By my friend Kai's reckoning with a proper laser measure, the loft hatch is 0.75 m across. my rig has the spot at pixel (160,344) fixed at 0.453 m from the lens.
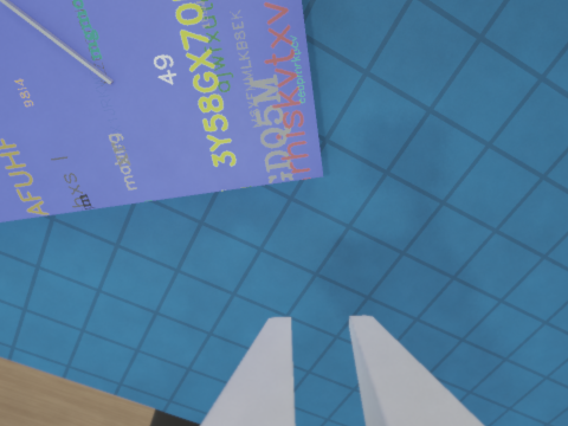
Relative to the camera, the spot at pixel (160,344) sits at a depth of 0.453 m.
